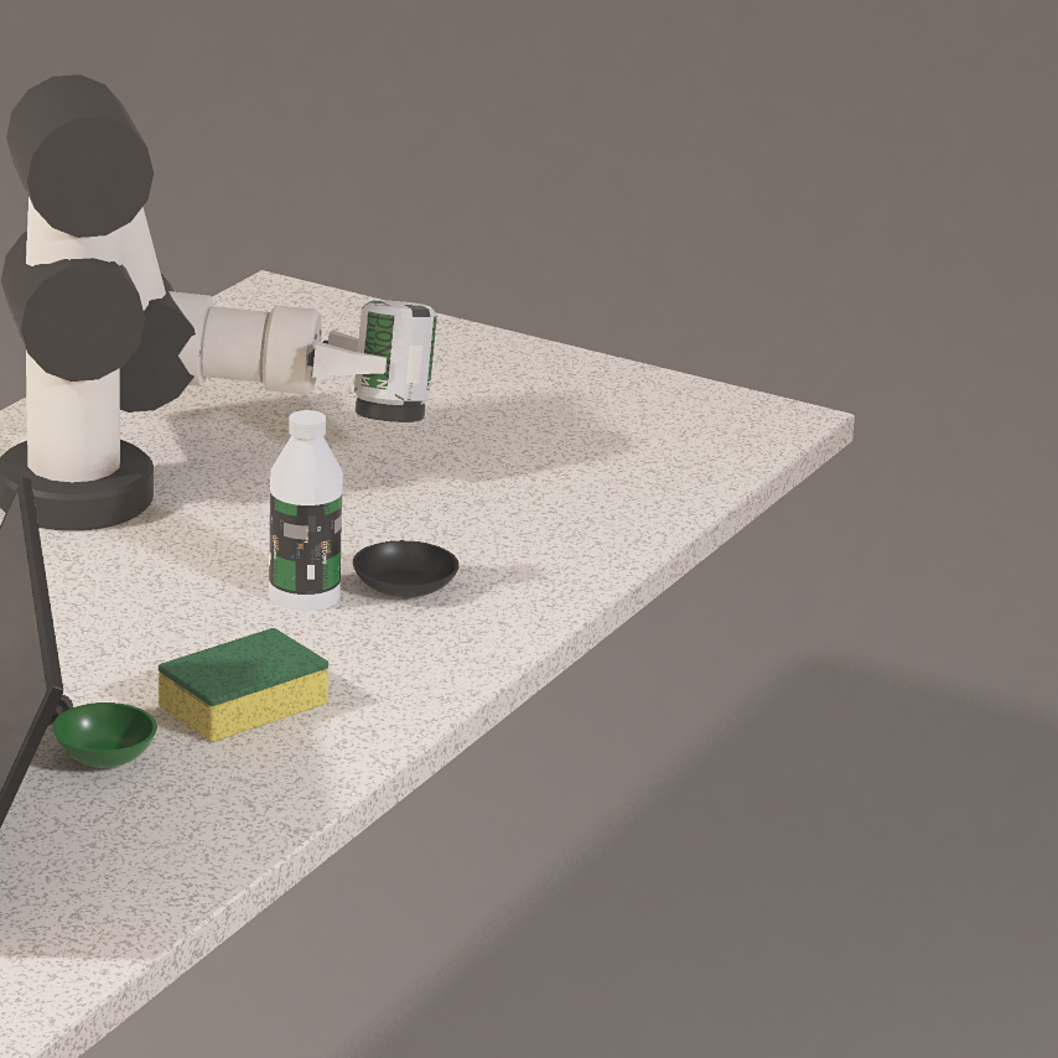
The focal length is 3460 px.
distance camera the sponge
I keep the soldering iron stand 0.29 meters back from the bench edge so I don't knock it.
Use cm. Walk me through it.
True span ≈ 13.0 cm
Edges: (165, 709), (323, 658)
Apparent span = √((323 − 165)² + (709 − 658)²) = 166 px
Depth = focal length × true span / apparent span = 3460 × 13.0 / 166 = 271.0 cm
